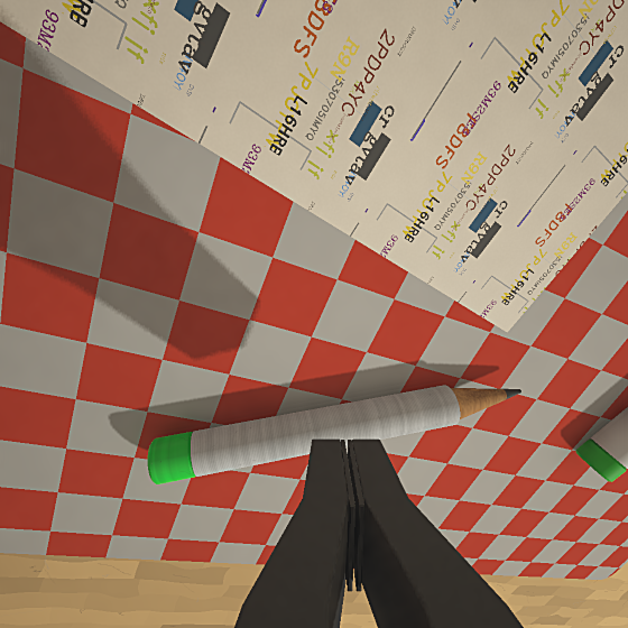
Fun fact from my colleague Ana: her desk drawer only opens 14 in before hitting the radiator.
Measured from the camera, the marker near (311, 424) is 5.1 in away.
